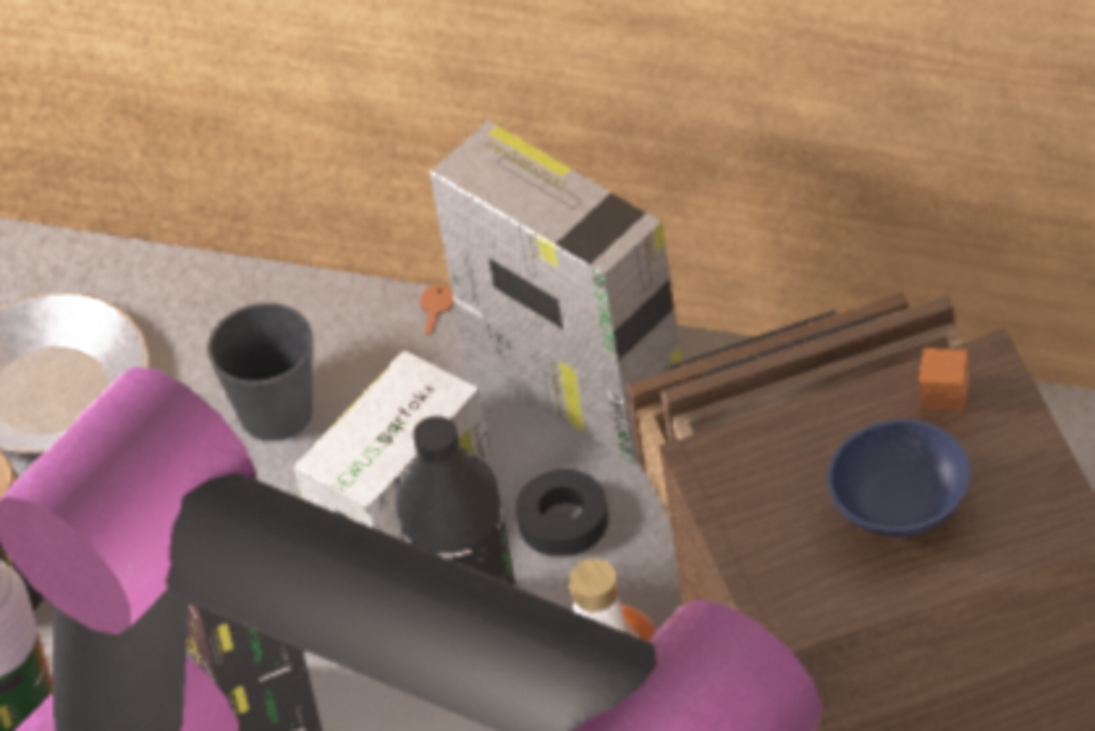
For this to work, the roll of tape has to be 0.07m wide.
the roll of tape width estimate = 0.06m
